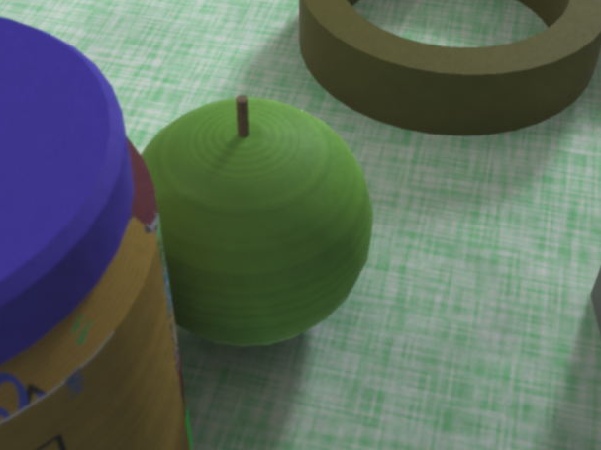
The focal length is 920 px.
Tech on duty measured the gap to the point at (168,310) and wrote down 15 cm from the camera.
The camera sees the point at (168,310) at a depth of 15 cm.
